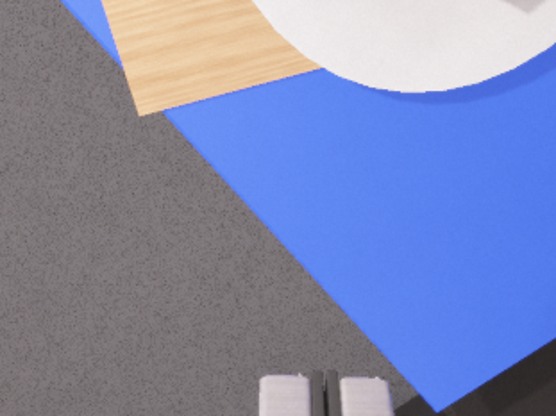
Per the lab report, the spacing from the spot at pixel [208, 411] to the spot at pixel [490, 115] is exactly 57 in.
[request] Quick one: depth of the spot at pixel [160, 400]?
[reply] 62.8 in.
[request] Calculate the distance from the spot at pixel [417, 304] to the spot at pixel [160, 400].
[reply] 52.1 in.
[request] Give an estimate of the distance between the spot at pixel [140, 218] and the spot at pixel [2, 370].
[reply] 21.4 in.
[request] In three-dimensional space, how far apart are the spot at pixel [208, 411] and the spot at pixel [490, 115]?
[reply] 57 in.
